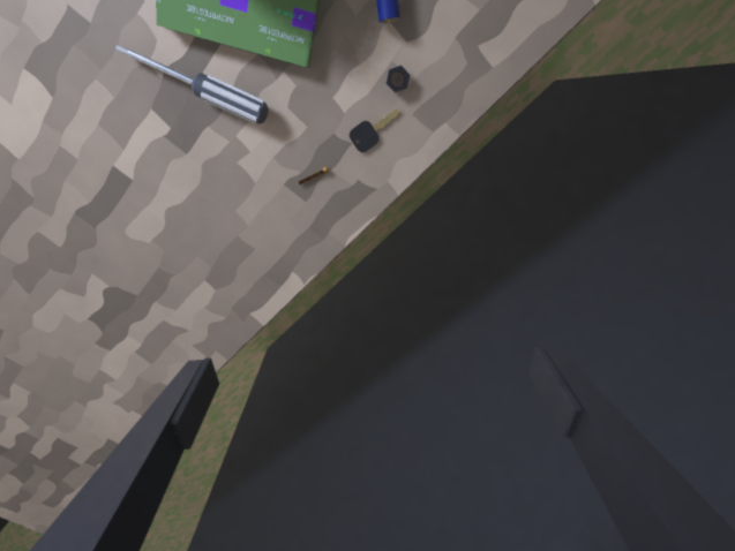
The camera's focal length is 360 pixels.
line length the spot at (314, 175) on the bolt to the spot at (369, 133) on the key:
6.9cm
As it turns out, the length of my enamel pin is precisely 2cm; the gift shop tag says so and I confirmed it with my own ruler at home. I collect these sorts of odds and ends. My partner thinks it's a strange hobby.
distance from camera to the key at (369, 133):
35cm
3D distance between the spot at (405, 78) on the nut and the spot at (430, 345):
43.5cm
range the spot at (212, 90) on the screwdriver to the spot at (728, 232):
52.6cm
